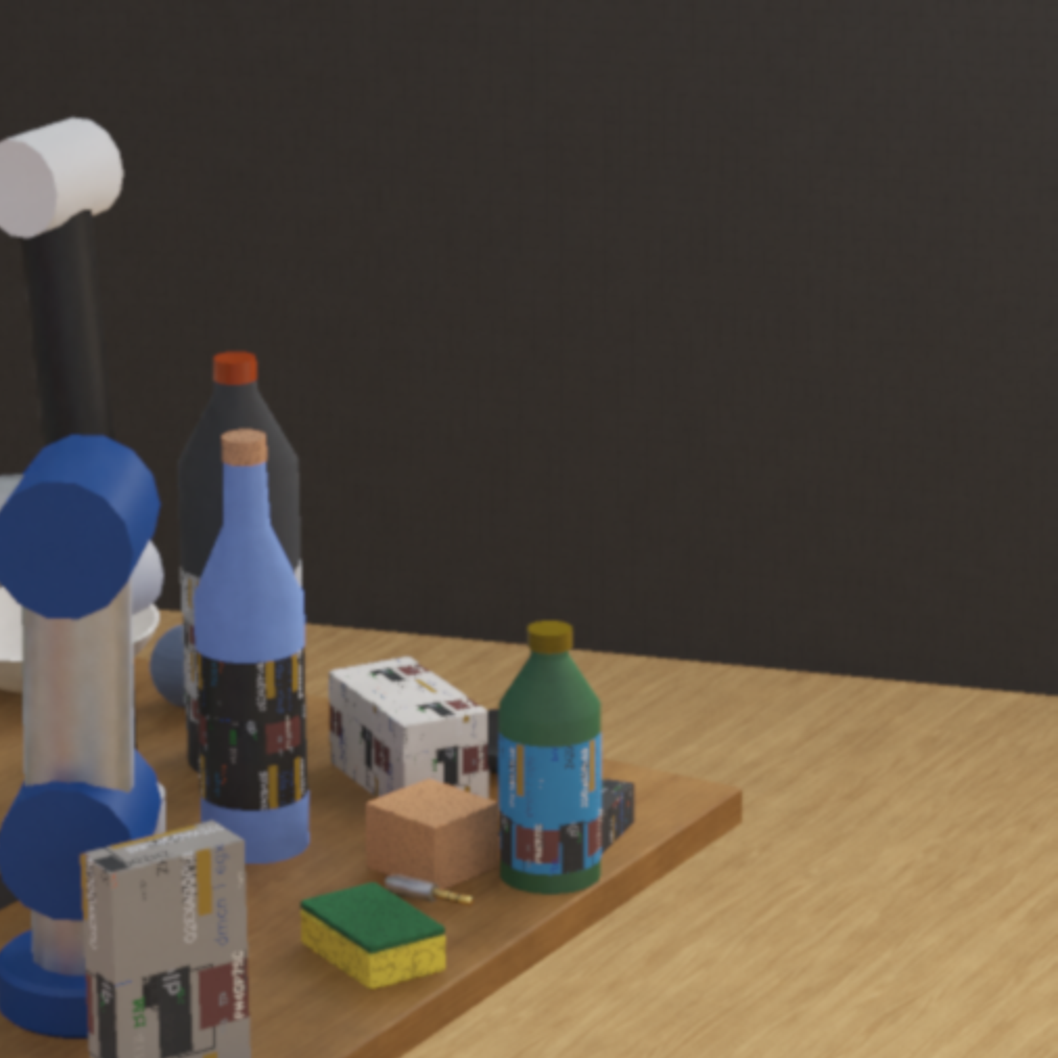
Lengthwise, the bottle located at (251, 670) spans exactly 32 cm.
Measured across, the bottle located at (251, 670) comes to 8 cm.
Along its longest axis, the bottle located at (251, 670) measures 32 cm.
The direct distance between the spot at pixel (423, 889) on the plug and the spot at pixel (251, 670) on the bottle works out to 20 cm.
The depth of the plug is 286 cm.
